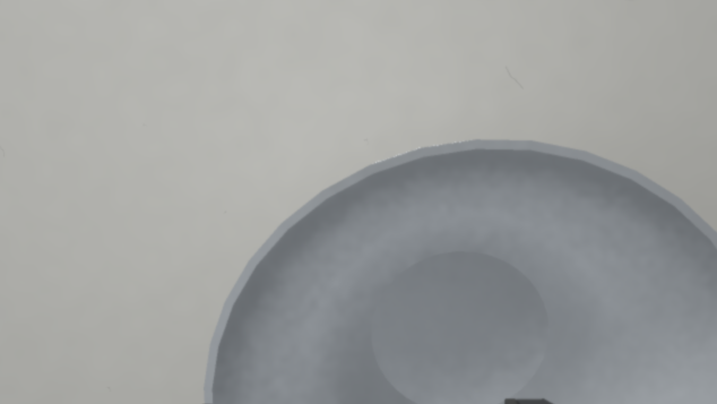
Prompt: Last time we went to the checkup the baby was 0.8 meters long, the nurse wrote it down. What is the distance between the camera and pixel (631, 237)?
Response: ~0.233 meters

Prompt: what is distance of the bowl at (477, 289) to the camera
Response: ~0.269 meters

